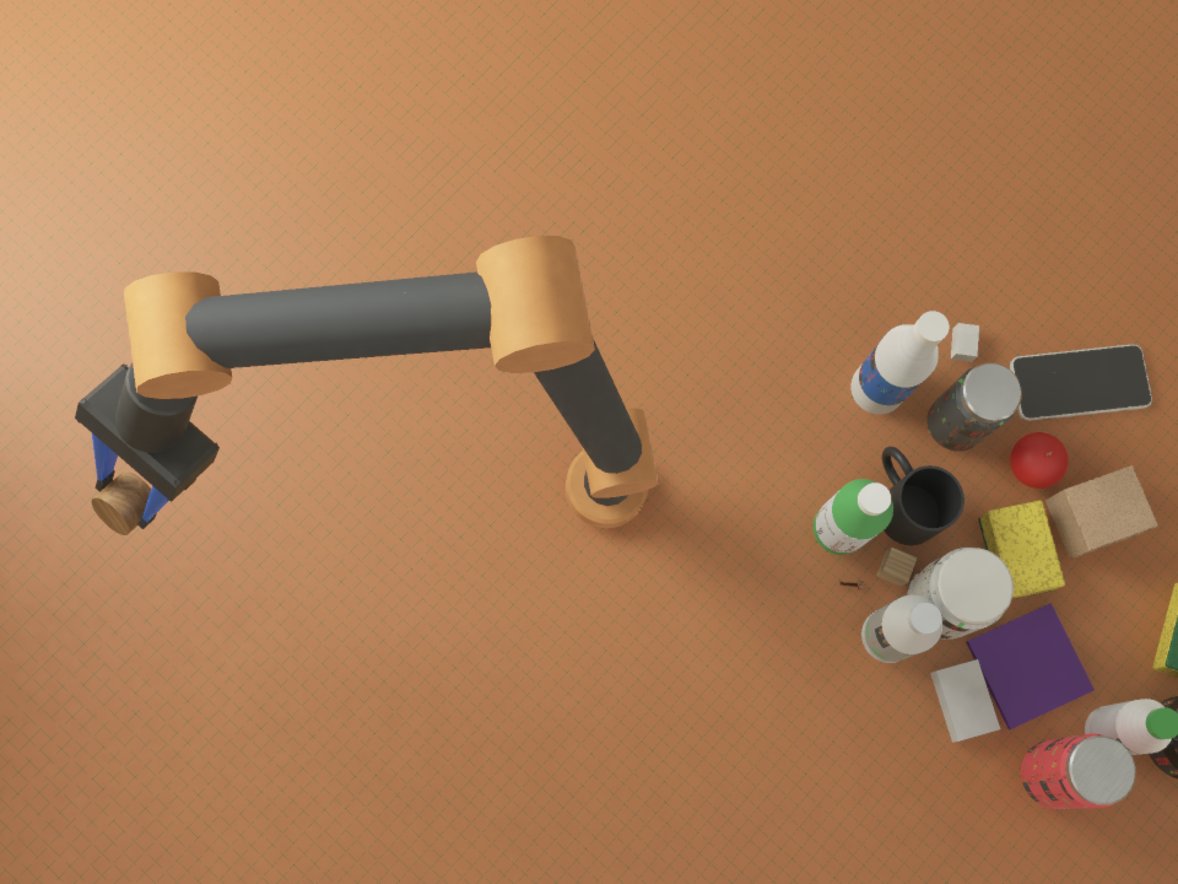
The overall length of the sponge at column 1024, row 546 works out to 0.09 metres.
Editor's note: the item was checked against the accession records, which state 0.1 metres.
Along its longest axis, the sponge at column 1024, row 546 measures 0.1 metres.
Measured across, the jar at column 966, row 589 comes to 0.09 metres.
